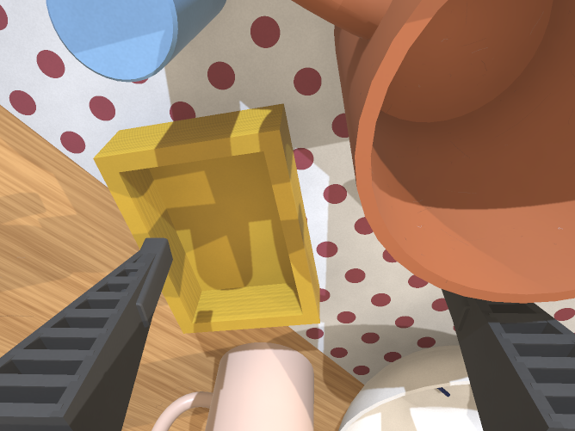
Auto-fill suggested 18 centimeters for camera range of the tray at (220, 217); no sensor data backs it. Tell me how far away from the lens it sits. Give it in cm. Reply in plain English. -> The z-distance from the camera to the tray at (220, 217) is 21.4 cm.
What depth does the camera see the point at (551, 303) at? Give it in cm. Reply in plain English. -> The range from the camera to the point at (551, 303) is 24.2 cm.
